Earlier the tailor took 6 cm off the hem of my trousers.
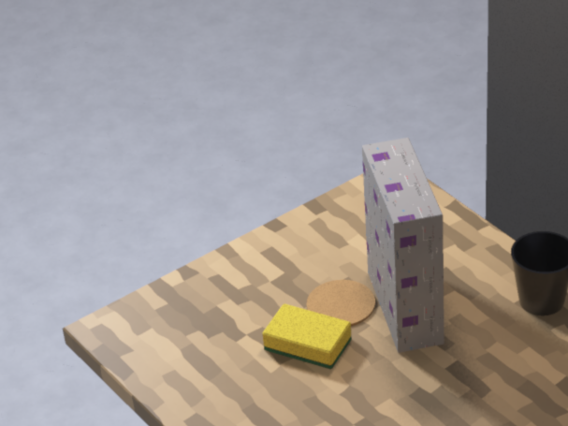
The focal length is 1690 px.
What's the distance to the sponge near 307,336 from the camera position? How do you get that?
Real size ≈ 9.8 cm
Opposite edges: (268, 324), (345, 347)
Apparent size = sqrt((345 - 268)^2 + (347 - 324)^2) = 80 px
Distance from the camera = focal length * real size / apparent size = 1690 * 9.8 / 80 = 207.0 cm
